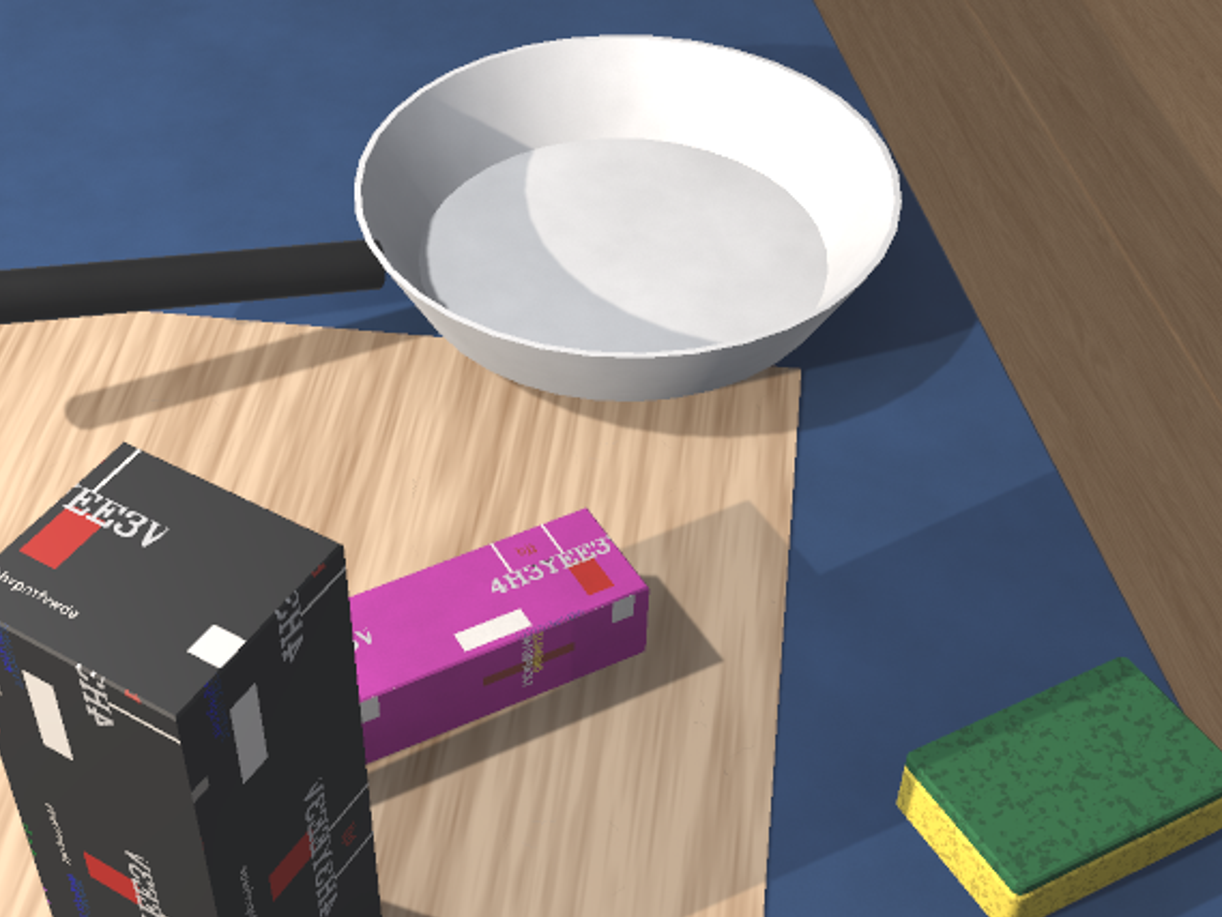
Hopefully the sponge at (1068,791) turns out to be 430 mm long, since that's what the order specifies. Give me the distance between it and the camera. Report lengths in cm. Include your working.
Actual size ~ 9.8 cm
Edge pixels: (936, 854), (1194, 726)
Size in pixels = sqrt((1194 - 936)**2 + (854 - 726)**2) = 288 px
Focal length ~ 1920 px
Distance = focal length * actual size / size in pixels = 1920 * 9.8 / 288 = 65.3 cm
